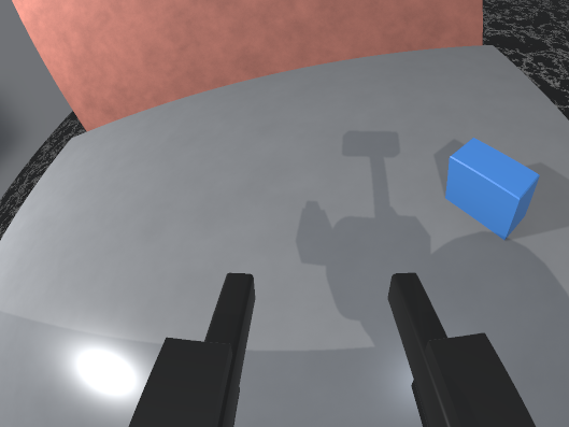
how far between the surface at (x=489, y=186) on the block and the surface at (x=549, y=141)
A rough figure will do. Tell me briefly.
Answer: Somewhere around 8 inches.
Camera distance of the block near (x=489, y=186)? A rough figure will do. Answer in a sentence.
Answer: The depth is 9 inches.
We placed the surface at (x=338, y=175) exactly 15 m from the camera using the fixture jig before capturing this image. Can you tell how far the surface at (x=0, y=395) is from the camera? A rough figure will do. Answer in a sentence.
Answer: The camera is 11 inches from the surface at (x=0, y=395).
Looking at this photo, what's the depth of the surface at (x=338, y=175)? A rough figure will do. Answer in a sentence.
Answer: 15 m can't be right. It looks like about 15 inches.
